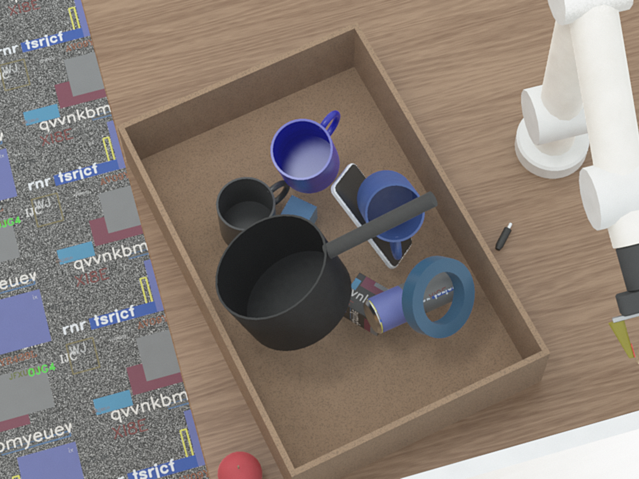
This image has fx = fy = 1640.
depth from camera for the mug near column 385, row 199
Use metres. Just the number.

2.41

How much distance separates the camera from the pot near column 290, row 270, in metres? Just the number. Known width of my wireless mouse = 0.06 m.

2.37

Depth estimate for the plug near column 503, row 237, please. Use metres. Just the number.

2.48

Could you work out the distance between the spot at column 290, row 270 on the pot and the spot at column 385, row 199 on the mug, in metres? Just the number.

0.18

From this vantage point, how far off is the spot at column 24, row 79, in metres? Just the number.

3.63

